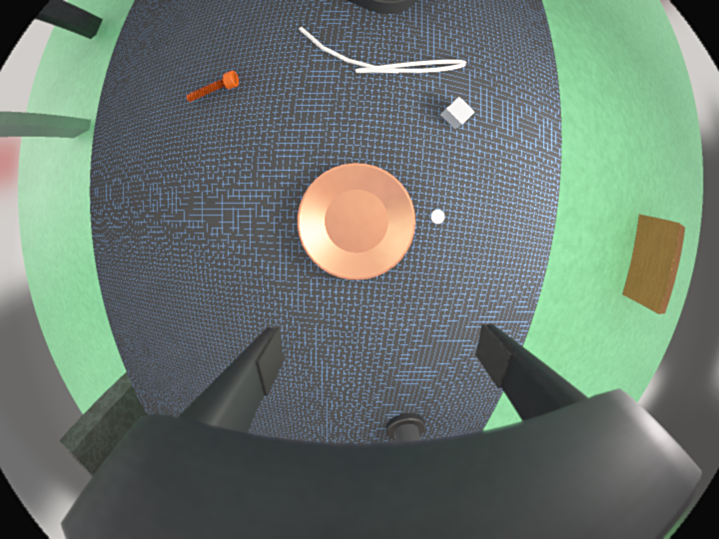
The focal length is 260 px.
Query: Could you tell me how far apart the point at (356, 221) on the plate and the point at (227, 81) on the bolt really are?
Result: Estimated: 316 millimeters.
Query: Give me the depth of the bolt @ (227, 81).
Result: Its depth is about 287 millimeters.
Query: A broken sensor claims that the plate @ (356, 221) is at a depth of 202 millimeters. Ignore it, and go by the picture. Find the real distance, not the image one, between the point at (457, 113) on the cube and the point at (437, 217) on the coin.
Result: approx 165 millimeters
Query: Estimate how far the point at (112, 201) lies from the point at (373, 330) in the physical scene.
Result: Estimated: 629 millimeters.
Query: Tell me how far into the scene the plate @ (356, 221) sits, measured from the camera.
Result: I'd say 378 millimeters.
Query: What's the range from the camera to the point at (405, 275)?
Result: It's 406 millimeters away.
